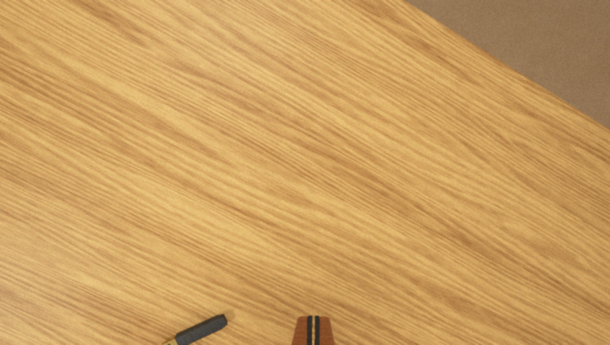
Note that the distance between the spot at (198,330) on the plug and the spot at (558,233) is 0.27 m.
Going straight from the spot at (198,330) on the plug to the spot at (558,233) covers 0.27 m.
